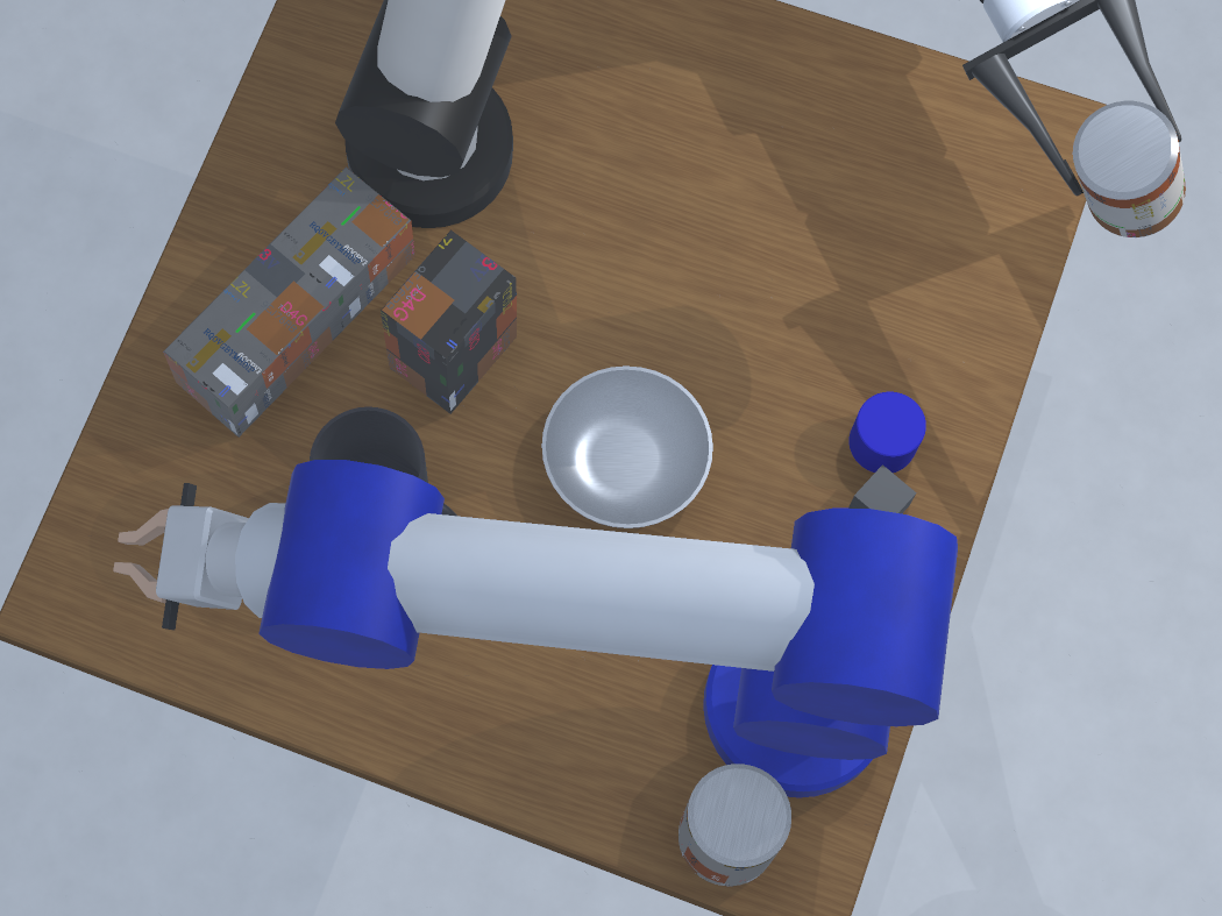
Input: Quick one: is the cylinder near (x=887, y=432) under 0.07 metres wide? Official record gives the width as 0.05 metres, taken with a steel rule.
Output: Yes.
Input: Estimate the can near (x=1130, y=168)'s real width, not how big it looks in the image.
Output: 0.06 metres wide.
